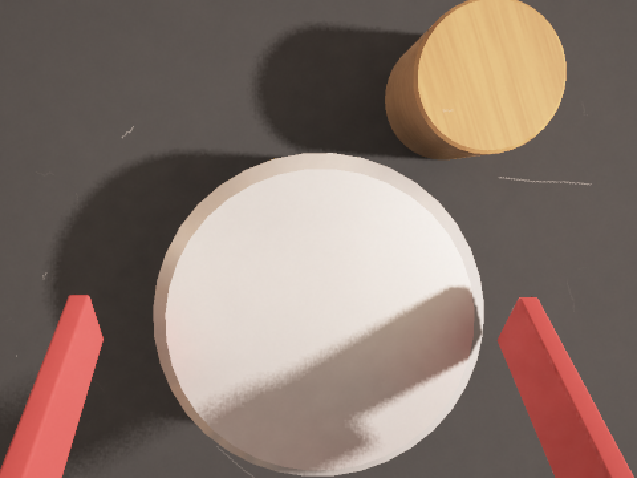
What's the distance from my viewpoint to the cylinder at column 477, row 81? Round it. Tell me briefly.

Close to 12 cm.

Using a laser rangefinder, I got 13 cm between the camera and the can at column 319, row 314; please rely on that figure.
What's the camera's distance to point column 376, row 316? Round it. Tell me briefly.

Depth: 13 cm.

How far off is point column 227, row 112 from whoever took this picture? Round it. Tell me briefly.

16 cm.

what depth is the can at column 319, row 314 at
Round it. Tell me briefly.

You said it's 13 cm.

